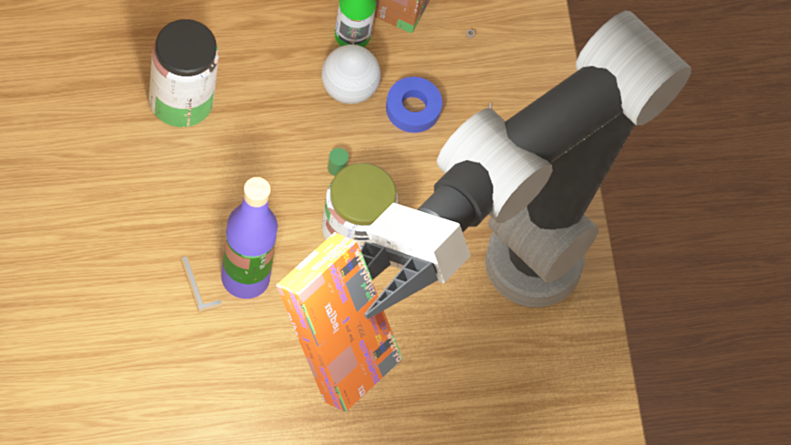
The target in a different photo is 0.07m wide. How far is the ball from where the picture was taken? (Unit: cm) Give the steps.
Actual size ≈ 7.3 cm
Edge pixels: (330, 95), (372, 53)
Size in the image = sqrt((372 - 330)^2 + (95 - 53)^2) = 59 px
Focal length ≈ 4260 px
Depth = focal length * actual size / size in the image = 4260 * 7.3 / 59 = 527.1 cm
